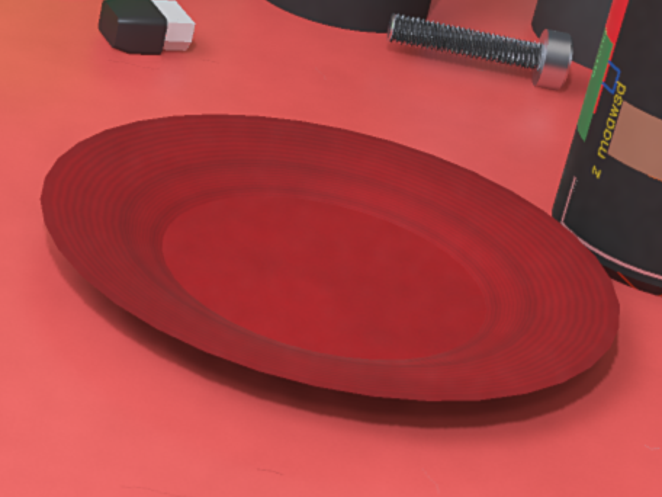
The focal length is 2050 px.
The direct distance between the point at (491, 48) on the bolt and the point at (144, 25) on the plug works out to 14 cm.
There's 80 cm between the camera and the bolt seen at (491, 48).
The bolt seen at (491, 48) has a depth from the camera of 80 cm.
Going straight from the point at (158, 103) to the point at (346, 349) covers 17 cm.
